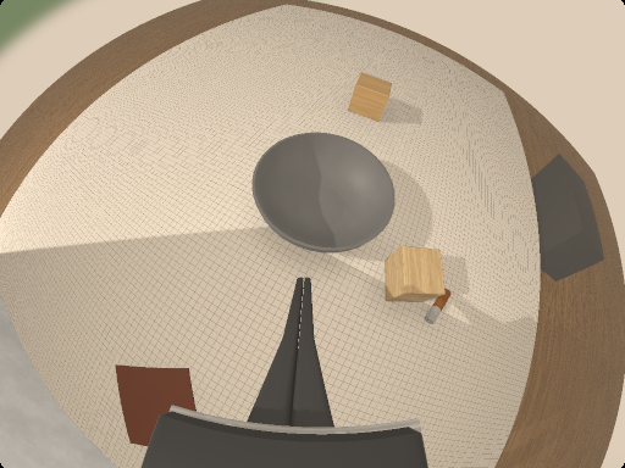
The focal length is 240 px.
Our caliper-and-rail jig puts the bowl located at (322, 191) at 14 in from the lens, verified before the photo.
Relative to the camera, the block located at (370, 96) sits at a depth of 16 in.
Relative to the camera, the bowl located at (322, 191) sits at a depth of 14 in.
